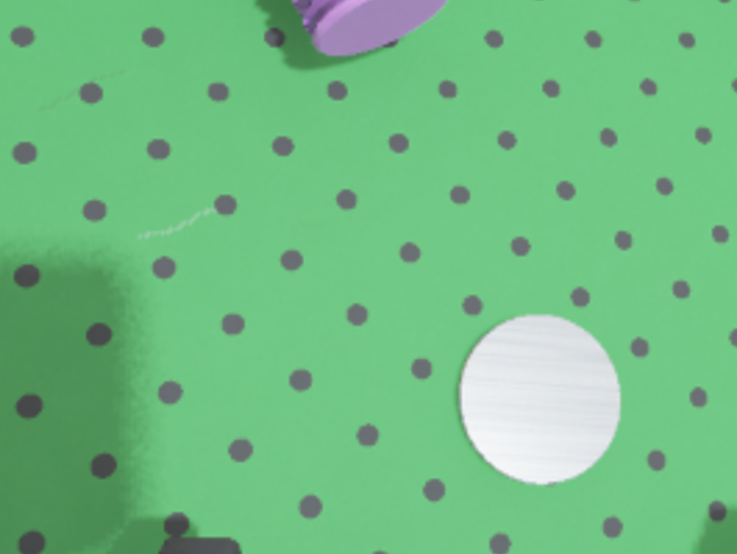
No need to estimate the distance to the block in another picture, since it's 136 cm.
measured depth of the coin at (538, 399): 15 cm
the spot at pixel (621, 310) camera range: 15 cm
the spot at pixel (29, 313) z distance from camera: 14 cm
